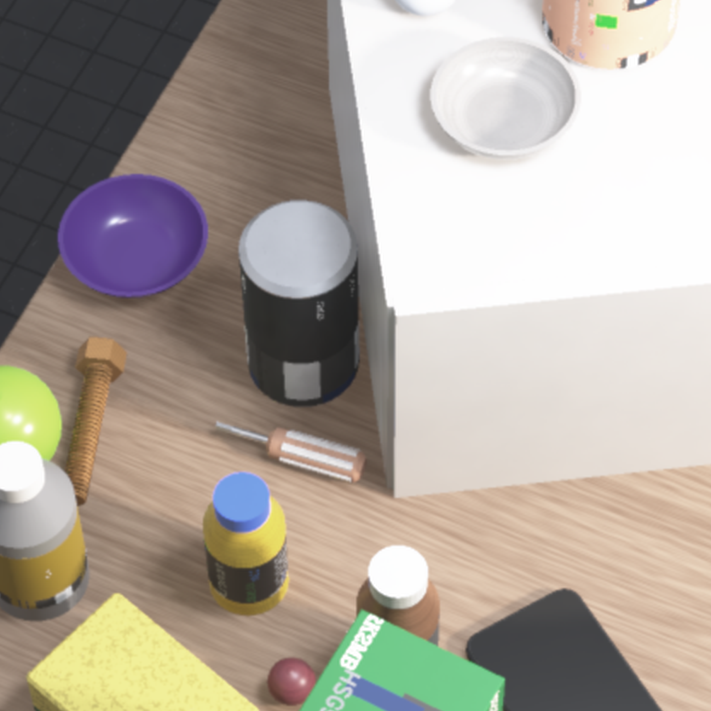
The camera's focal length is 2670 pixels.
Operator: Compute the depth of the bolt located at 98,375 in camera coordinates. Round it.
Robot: 1.6 m
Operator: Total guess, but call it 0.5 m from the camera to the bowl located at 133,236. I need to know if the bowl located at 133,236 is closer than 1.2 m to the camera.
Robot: No
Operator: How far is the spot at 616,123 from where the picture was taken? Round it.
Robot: 1.4 m
